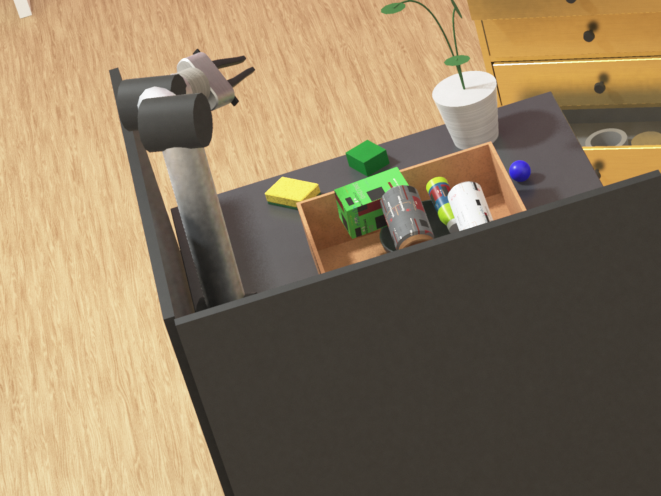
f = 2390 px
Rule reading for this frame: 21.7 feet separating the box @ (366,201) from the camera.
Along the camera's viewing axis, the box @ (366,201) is 21.7 feet out.
